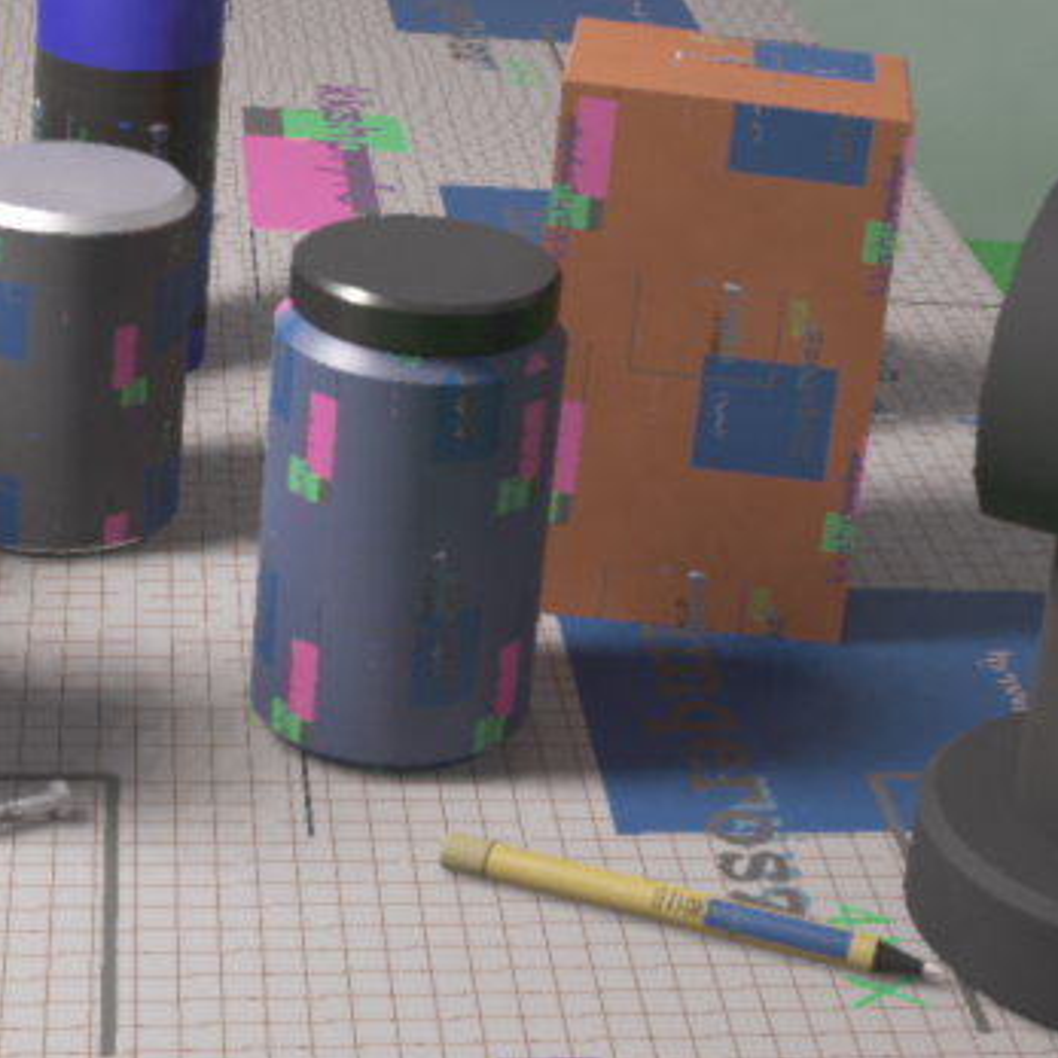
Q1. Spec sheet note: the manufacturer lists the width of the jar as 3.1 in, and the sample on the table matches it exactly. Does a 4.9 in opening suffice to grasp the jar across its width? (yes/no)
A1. yes

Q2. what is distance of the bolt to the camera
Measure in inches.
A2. 30.8 in

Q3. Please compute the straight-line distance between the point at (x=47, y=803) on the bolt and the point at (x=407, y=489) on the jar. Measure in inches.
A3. 4.9 in

